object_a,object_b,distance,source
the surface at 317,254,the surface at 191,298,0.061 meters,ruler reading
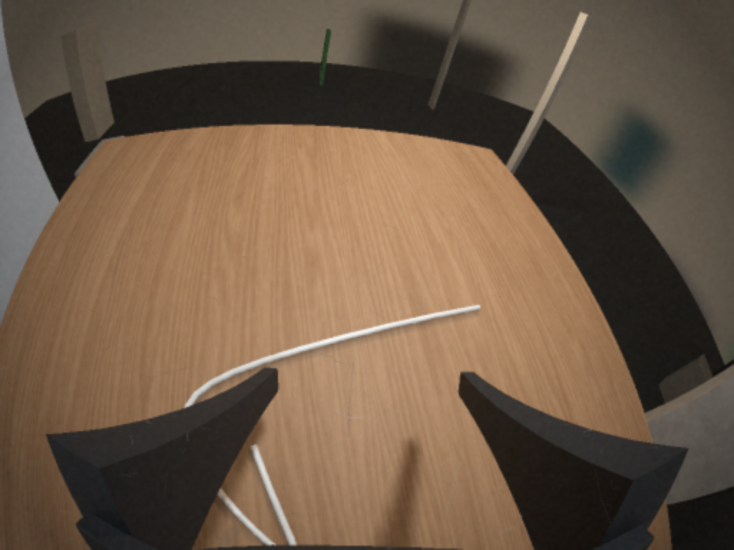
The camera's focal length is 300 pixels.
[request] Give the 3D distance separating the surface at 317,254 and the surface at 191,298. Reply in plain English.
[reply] The segment joining the surface at 317,254 and the surface at 191,298 has a length of 0.061 meters.
